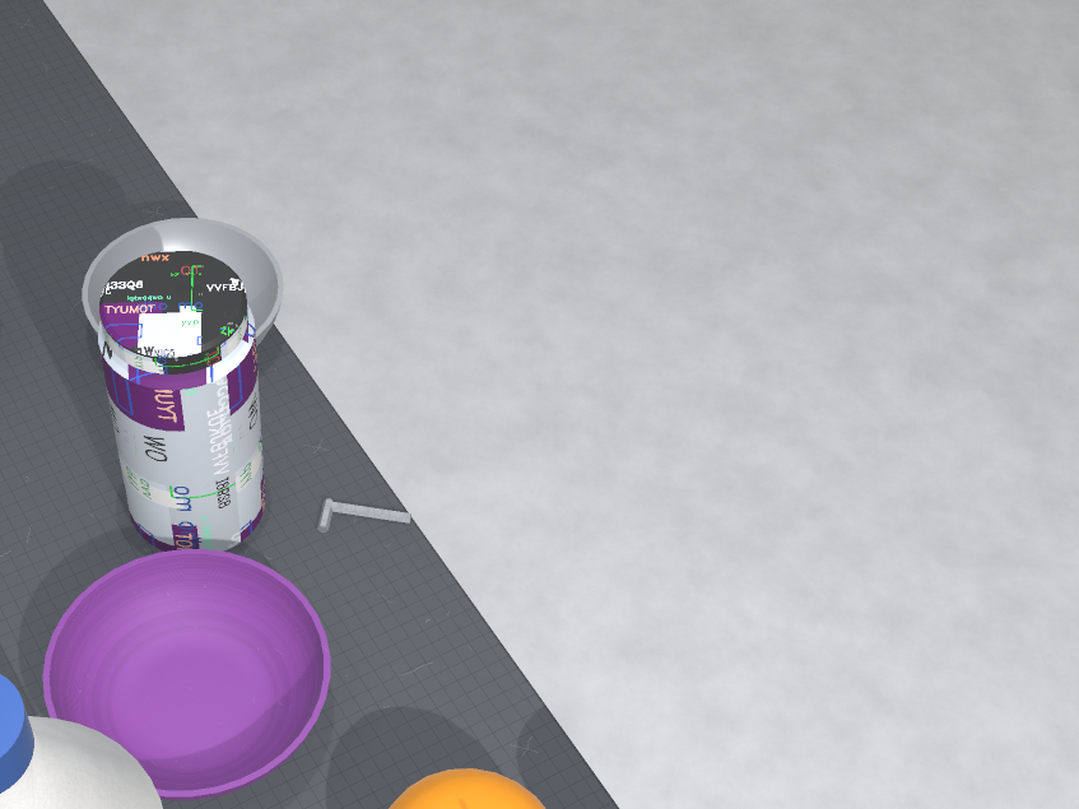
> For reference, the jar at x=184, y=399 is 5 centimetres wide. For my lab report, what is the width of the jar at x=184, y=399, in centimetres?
5 centimetres
